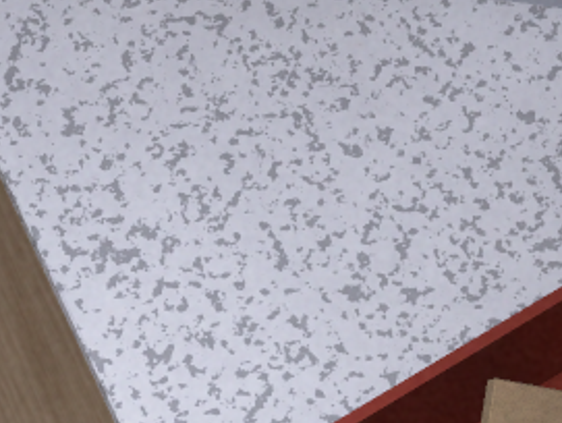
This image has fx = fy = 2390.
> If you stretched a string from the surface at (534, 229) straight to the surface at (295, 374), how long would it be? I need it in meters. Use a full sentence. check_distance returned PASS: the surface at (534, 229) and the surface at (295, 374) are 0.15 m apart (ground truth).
The segment joining the surface at (534, 229) and the surface at (295, 374) has a length of 0.15 m.
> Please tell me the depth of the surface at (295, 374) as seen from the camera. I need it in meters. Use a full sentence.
Relative to the camera, the surface at (295, 374) sits at a depth of 1.21 m.
